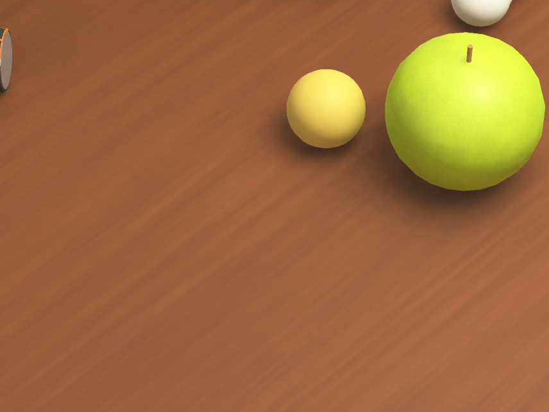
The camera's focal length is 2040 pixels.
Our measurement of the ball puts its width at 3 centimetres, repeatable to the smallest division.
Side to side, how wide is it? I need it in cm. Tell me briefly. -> 3 cm
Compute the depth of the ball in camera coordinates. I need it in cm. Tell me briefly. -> That's 77.4 cm.
